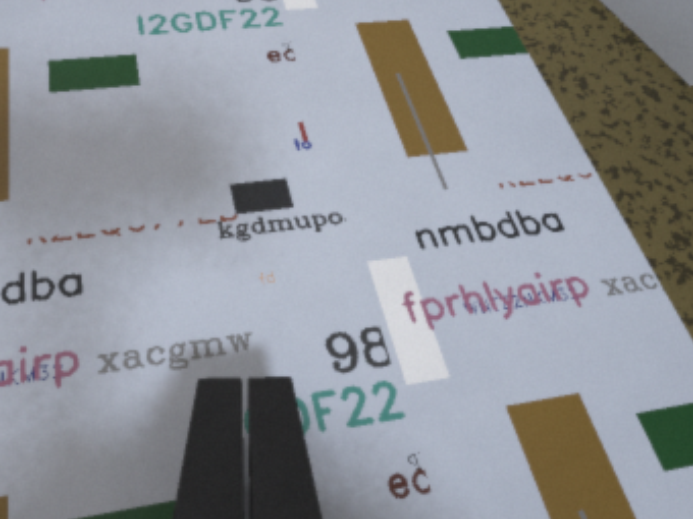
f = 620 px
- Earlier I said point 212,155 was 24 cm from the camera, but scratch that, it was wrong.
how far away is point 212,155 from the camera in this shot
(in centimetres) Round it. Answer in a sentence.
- Along the camera's viewing axis, point 212,155 is 16 cm out.
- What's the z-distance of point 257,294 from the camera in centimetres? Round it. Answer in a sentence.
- Point 257,294 has a depth from the camera of 15 cm.
